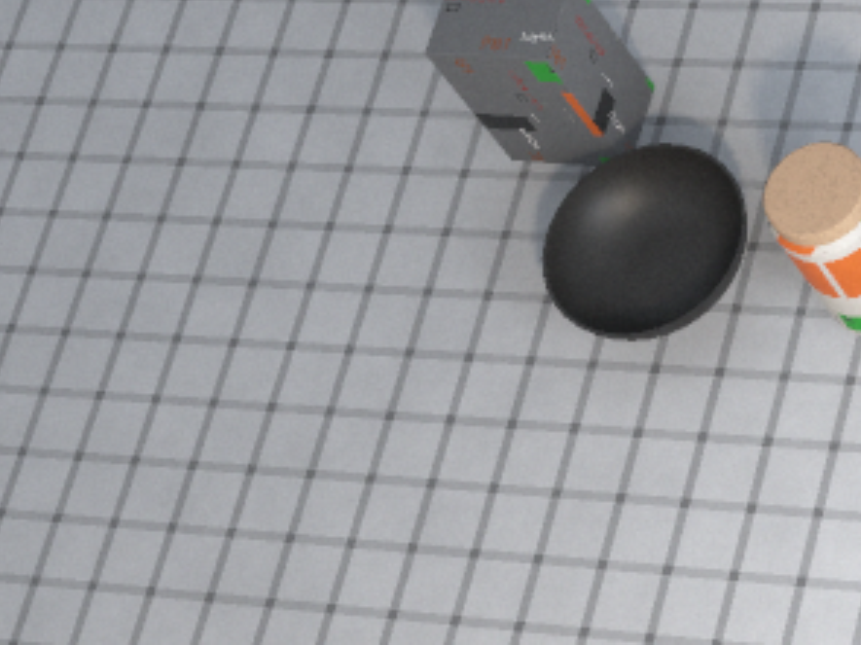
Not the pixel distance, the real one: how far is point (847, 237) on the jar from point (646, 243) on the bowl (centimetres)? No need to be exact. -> about 24 cm
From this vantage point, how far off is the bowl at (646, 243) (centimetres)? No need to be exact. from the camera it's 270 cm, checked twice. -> 270 cm
